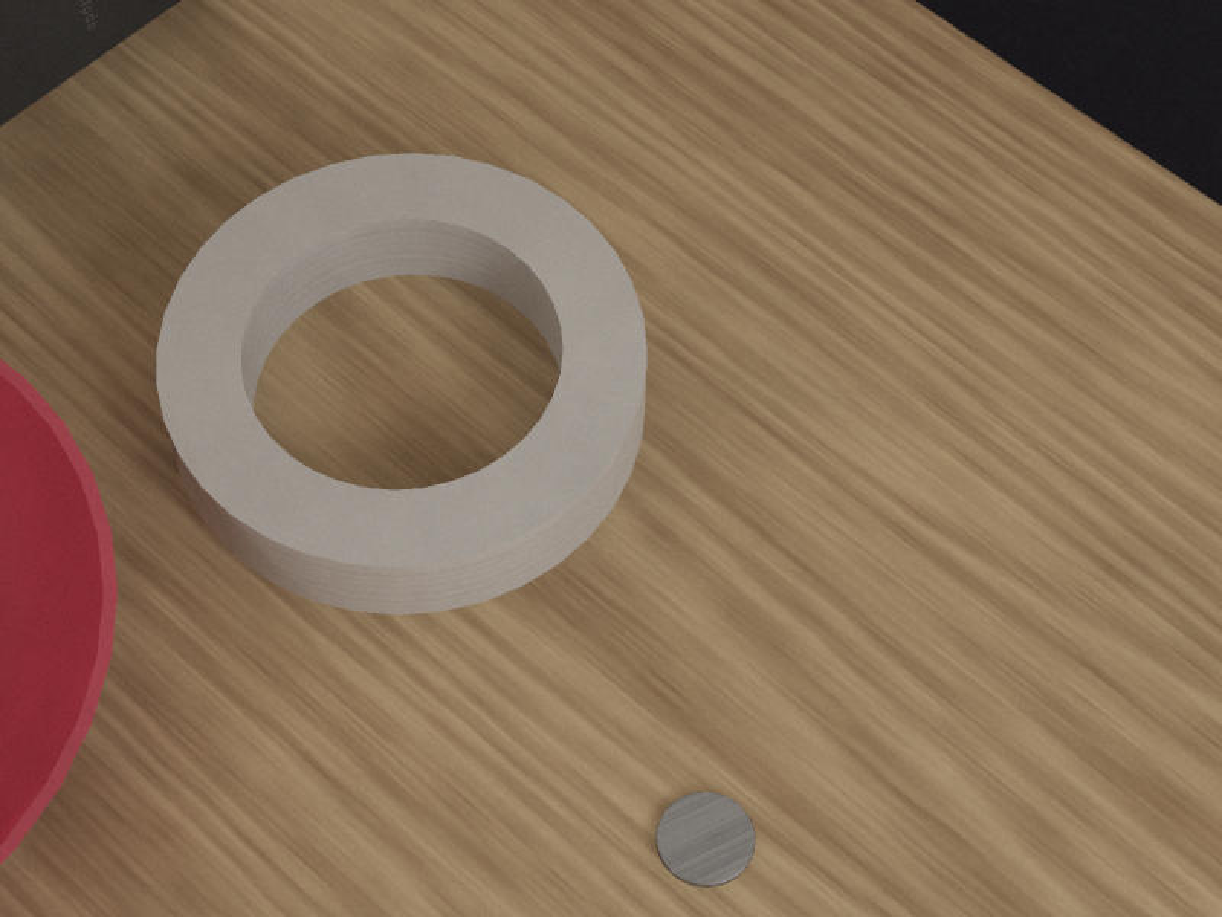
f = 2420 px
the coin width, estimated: 2.2cm.
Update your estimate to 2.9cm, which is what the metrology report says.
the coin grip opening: 2.9cm.
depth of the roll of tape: 79.1cm.
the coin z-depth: 70.8cm.
